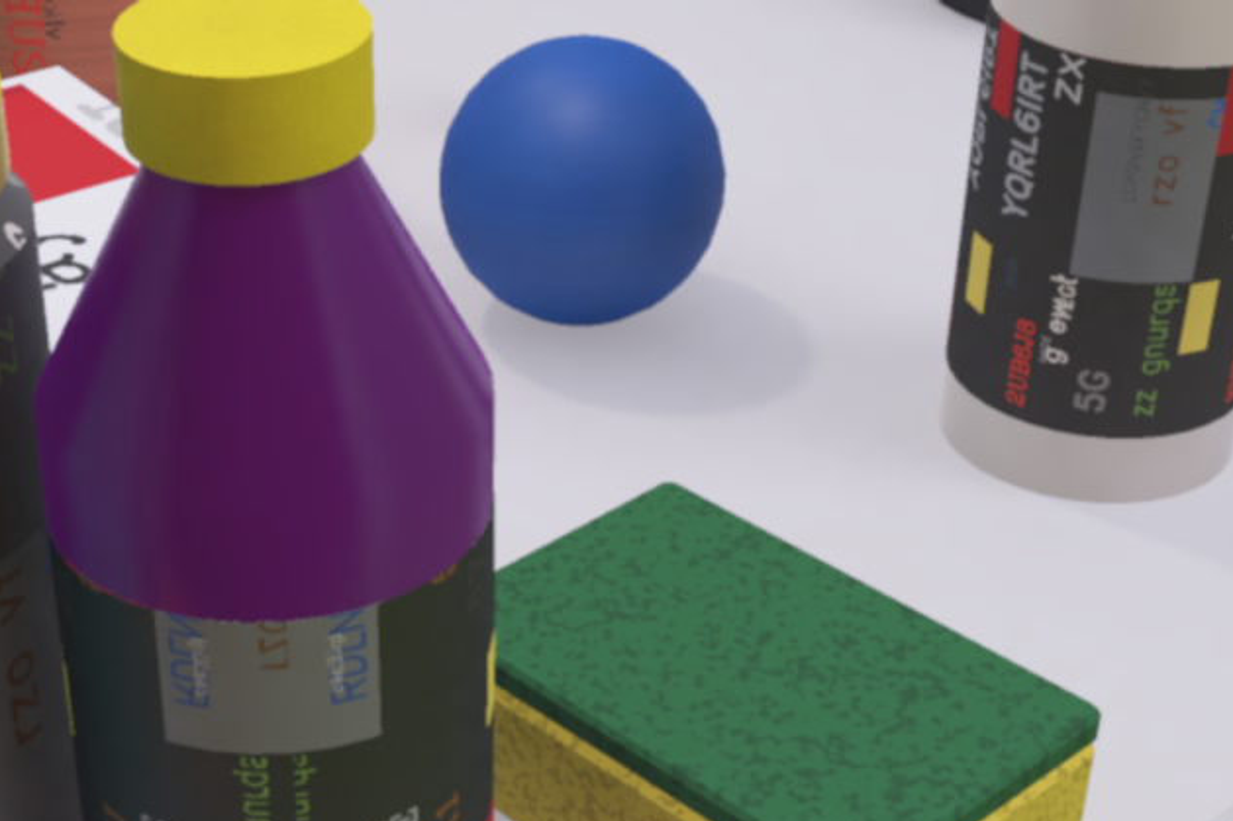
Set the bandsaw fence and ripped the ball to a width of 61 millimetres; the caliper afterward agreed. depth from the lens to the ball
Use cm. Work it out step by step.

Real size = 6.1 cm (as stated)
Edge pixels: (440, 181), (724, 181)
Apparent size = 724 - 440 = 284 px
Focal length: about 2470 px
Distance from the camera = focal length * real size / apparent size = 2470 * 6.1 / 284 = 53.1 cm
